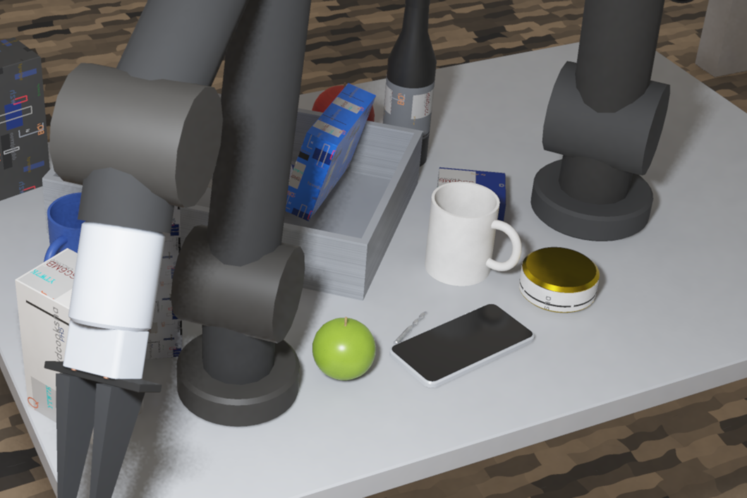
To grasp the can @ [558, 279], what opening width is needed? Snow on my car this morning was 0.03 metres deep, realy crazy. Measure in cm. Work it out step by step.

Distance from the camera: about 148.7 cm
Opposite edges: (521, 273), (597, 286)
Size in pixels = sqrt((597 - 521)^2 + (286 - 273)^2) = 77 px
Focal length: about 1370 px
Real size = distance from the camera * size in pixels / focal length = 148.7 * 77 / 1370 = 8.4 cm
